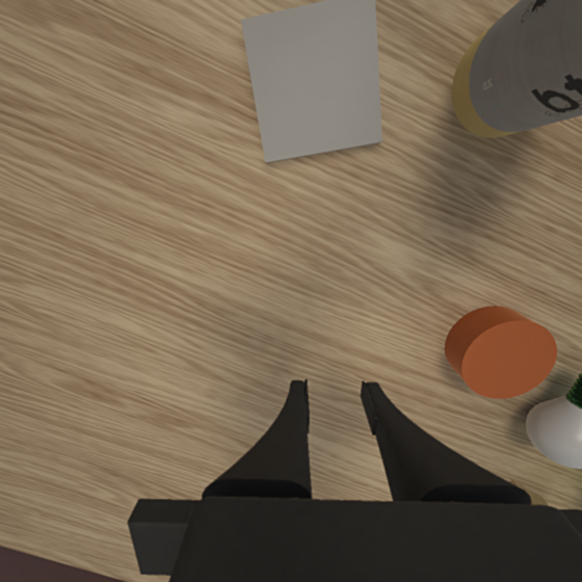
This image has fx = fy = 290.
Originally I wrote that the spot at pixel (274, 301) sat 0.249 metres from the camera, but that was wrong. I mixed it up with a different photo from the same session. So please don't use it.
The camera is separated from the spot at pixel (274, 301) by 0.175 metres.
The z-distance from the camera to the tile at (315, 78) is 0.132 metres.
